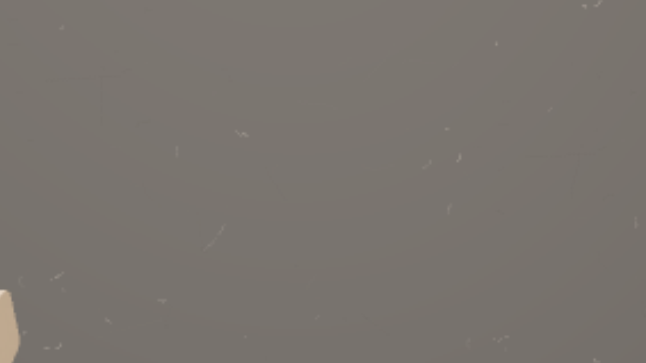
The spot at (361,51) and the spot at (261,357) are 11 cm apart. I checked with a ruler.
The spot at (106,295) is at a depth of 34.9 cm.
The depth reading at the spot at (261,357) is 35.7 cm.
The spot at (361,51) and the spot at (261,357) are 11 cm apart.
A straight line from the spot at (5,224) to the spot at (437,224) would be 13 cm long.
